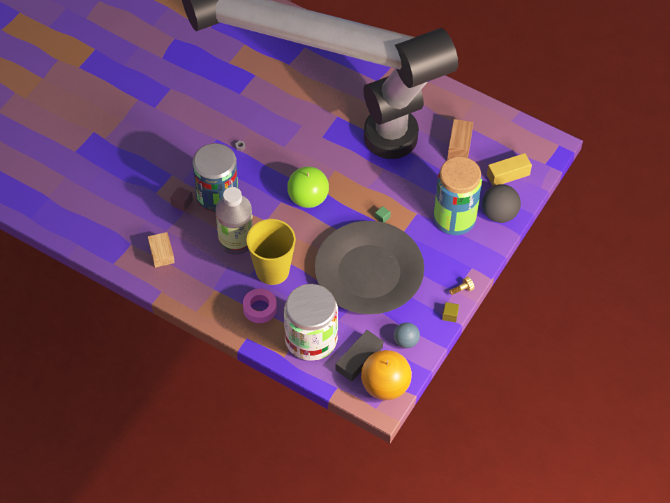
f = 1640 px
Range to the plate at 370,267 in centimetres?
279
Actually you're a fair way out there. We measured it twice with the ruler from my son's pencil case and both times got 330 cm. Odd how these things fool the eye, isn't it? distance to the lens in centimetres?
330
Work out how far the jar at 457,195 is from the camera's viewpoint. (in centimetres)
322
